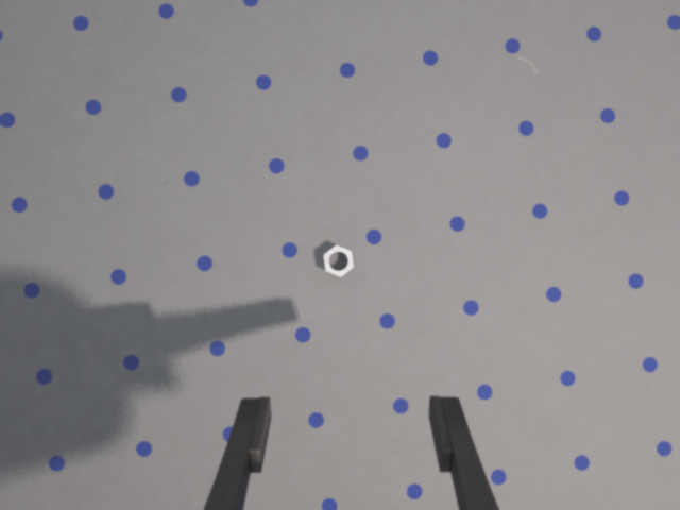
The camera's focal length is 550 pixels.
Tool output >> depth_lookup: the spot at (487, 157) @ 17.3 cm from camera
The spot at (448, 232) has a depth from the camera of 17.2 cm.
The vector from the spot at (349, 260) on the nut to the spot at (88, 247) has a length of 8 cm.
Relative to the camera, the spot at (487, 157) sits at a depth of 17.3 cm.
